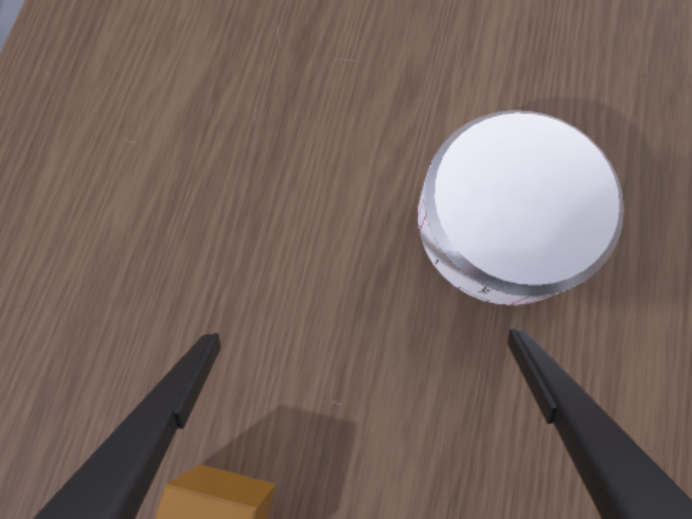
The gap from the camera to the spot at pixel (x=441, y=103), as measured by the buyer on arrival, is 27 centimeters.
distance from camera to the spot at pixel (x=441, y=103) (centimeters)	27
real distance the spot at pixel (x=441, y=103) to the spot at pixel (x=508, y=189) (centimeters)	8.7
